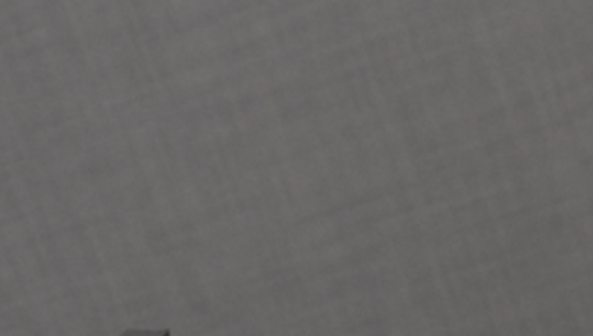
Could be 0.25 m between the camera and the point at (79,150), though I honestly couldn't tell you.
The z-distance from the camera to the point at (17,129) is 0.18 m.
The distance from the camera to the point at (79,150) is 0.18 m.
